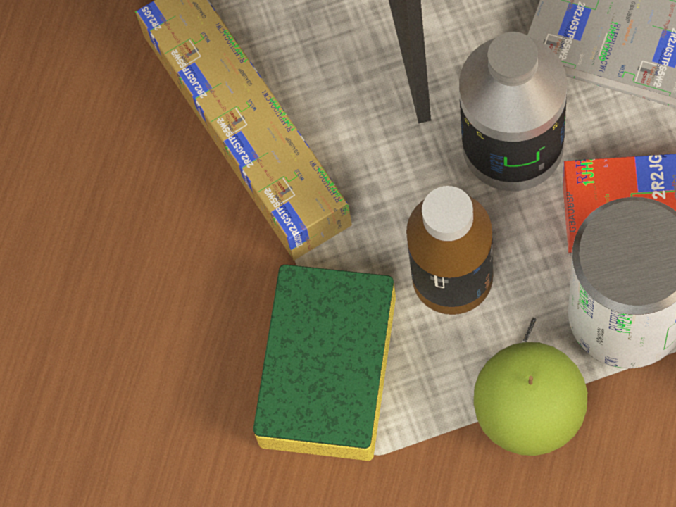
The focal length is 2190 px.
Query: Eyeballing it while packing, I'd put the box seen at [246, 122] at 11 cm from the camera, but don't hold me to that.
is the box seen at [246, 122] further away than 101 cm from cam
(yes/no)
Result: Yes
